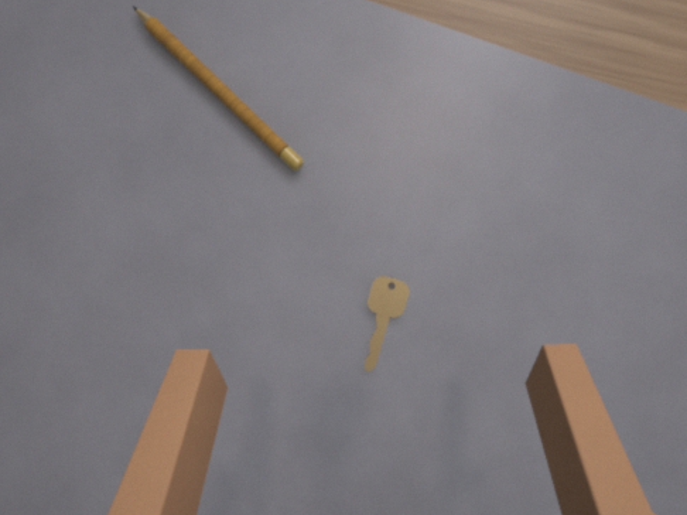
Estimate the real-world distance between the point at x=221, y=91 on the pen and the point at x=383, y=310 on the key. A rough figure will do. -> I get 14 cm.
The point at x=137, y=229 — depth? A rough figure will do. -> It's 25 cm away.
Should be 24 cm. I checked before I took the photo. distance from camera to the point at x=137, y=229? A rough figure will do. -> The answer is 24 cm.
